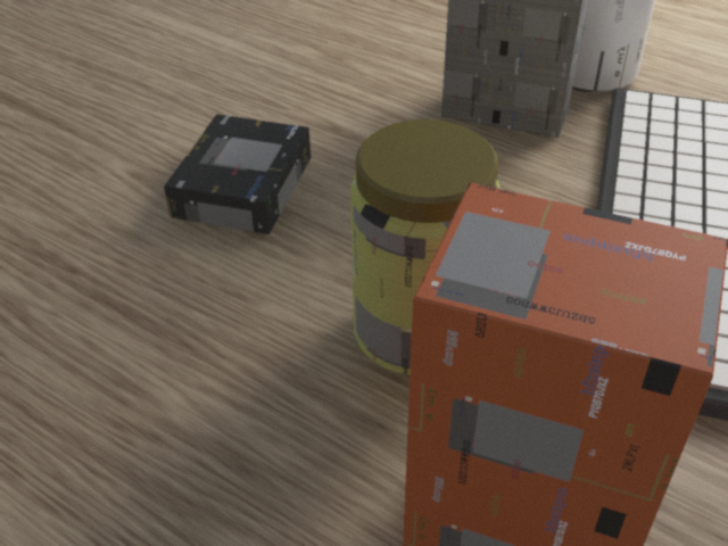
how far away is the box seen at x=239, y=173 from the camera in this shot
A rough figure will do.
56cm
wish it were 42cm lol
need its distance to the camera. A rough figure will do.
56cm
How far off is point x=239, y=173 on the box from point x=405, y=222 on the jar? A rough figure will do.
20cm
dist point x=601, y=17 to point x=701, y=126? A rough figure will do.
11cm
